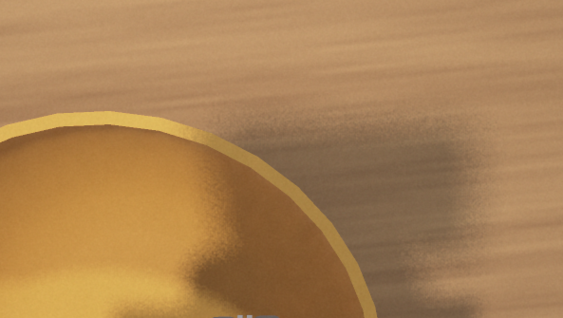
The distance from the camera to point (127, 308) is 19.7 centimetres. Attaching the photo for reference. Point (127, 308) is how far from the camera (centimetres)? 19.7
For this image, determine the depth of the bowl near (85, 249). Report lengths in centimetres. 19.2
